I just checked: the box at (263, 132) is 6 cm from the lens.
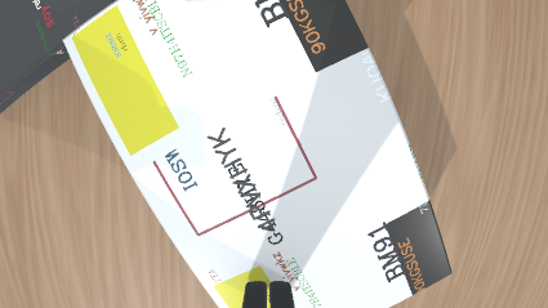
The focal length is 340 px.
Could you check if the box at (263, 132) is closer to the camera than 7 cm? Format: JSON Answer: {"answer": true}
